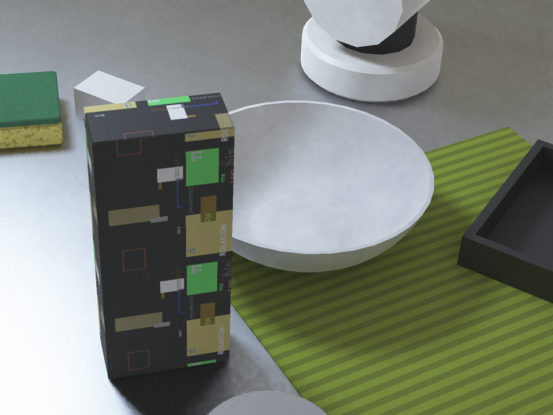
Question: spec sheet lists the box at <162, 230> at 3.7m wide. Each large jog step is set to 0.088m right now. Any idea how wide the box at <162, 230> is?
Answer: 3.7m can't be right. It looks like about 0.083m.

